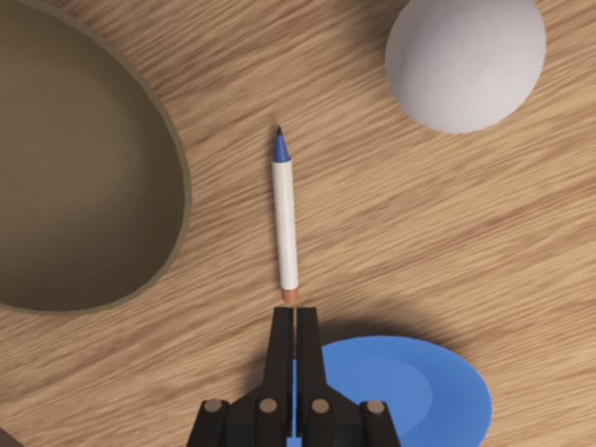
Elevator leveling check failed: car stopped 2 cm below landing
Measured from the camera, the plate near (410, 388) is 30 cm away.
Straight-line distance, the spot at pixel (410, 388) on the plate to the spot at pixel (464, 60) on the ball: 22 cm.
